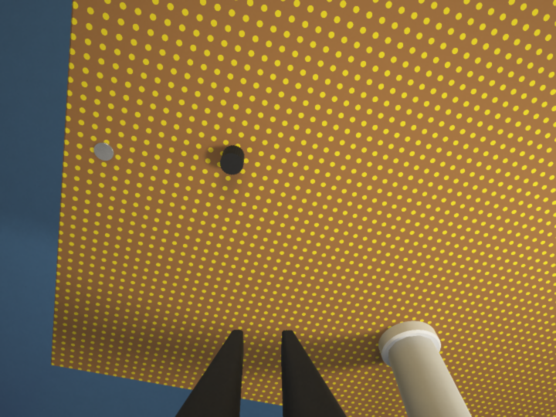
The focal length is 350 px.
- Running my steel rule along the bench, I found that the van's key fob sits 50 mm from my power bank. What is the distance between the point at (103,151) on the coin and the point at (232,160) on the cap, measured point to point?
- 143 mm
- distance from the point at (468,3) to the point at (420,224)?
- 241 mm
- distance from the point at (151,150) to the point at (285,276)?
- 235 mm
